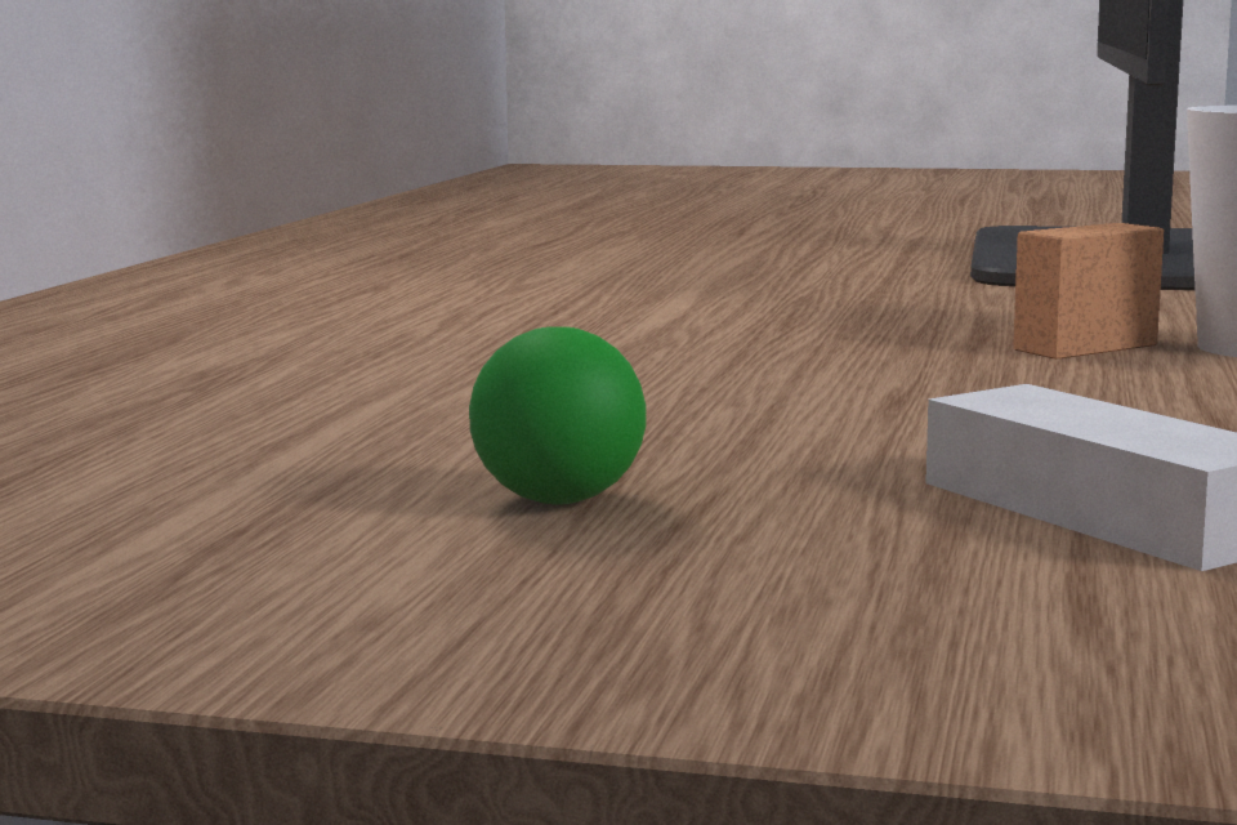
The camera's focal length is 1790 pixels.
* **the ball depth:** 543 mm.
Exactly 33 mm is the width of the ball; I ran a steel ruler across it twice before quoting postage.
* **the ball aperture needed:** 33 mm.
